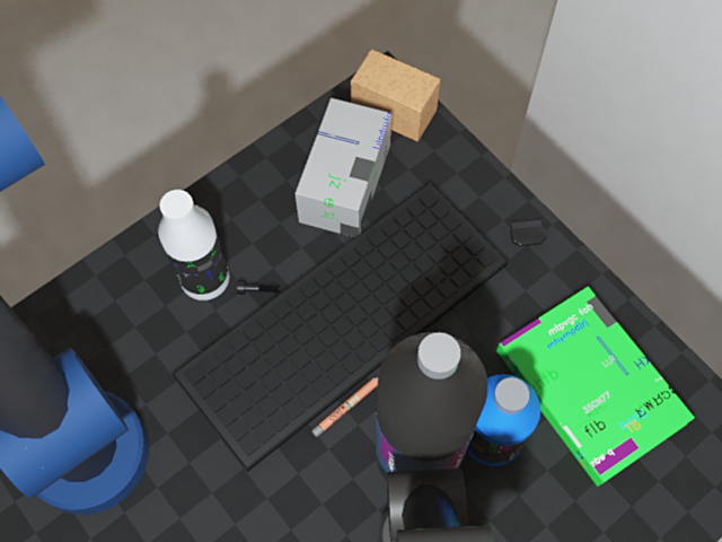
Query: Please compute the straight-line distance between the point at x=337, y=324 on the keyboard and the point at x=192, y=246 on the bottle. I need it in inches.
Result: 7.1 inches.
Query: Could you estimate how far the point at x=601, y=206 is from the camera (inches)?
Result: 66.5 inches.
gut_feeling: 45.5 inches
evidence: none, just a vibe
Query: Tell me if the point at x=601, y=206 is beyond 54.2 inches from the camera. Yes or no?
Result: Yes.
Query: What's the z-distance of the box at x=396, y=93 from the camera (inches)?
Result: 41.9 inches.
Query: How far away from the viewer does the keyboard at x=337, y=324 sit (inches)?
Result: 39.5 inches.
